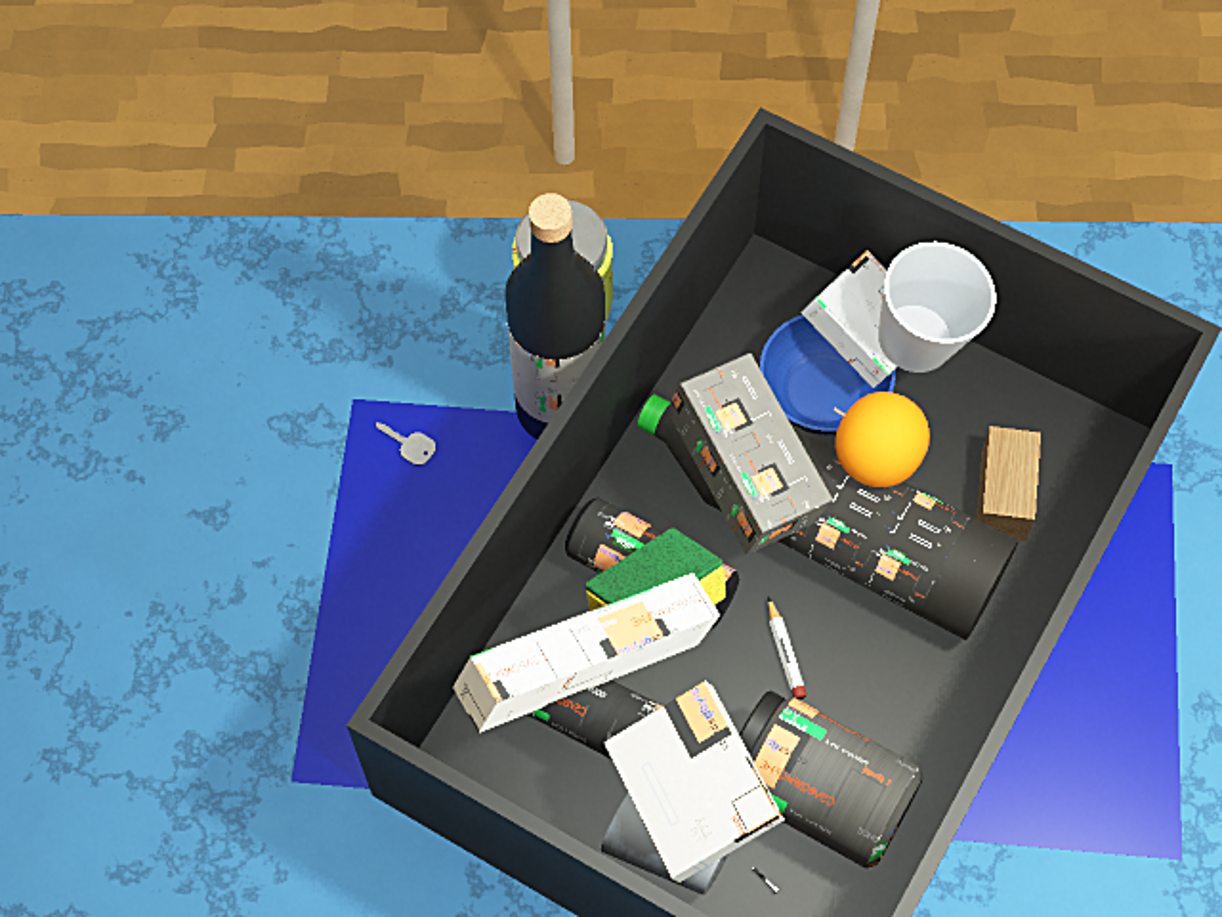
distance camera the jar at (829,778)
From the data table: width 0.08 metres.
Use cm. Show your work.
Actual span = 8.0 cm (given)
Edge pixels: (793, 827), (847, 728)
Apparent span = sqrt((847 - 793)^2 + (827 - 728)^2) = 113 px
Focal length: about 2120 px
Depth = focal length * actual span / apparent span = 2120 * 8.0 / 113 = 150.1 cm
